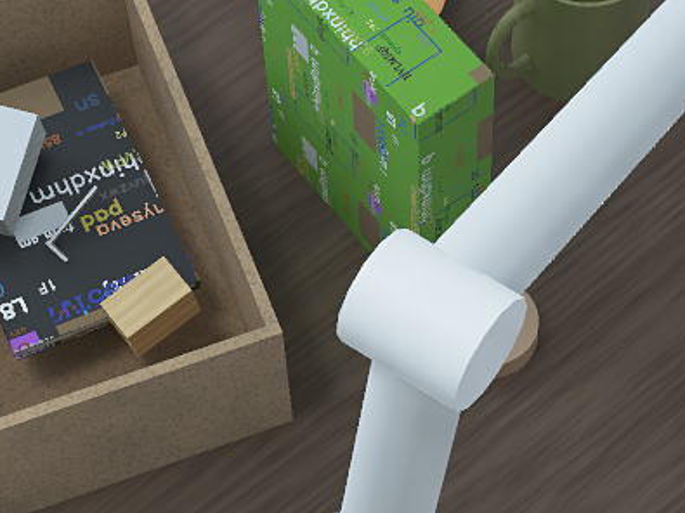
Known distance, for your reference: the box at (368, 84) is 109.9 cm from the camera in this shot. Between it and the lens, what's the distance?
No need to estimate: it's 109.9 cm.
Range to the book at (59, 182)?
It's 121.1 cm away.
